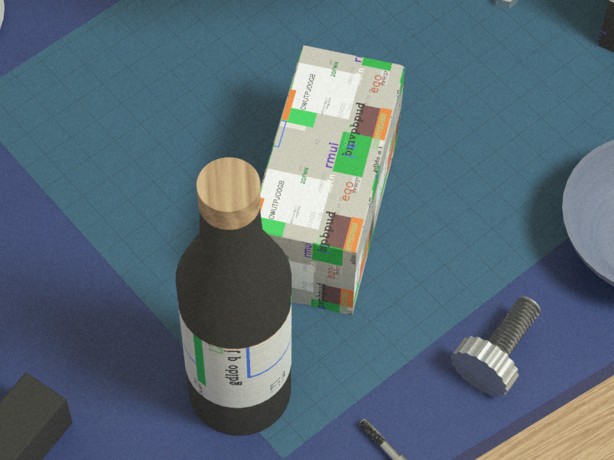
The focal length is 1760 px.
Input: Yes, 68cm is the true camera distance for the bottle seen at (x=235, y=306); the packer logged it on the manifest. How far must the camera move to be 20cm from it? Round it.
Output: 48cm
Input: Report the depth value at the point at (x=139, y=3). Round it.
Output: 90cm
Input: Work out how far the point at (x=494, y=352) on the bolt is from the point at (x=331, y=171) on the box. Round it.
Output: 11cm
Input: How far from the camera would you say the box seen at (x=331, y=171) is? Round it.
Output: 78cm
